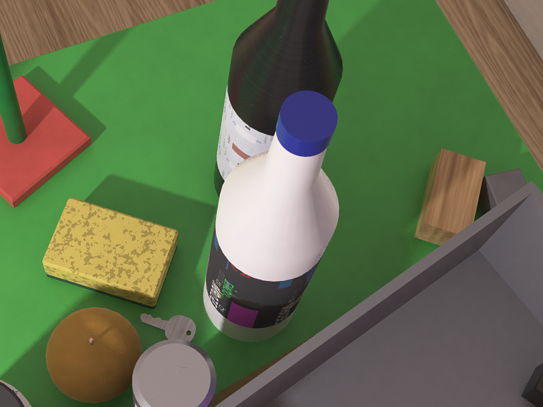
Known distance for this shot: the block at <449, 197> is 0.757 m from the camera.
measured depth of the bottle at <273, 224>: 0.531 m
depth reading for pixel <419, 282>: 0.678 m
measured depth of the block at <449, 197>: 0.757 m
